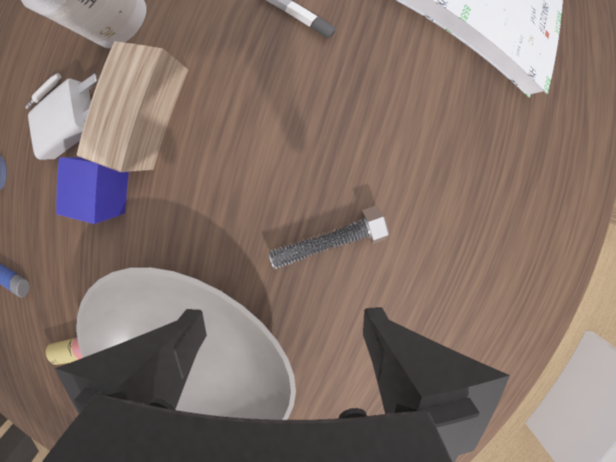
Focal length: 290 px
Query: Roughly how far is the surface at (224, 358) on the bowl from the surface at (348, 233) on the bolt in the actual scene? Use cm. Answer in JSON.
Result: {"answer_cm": 12.7}
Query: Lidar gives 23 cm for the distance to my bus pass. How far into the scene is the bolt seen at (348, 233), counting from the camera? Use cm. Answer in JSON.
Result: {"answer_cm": 16}
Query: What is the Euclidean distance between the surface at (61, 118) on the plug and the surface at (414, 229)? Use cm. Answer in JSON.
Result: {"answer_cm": 24.3}
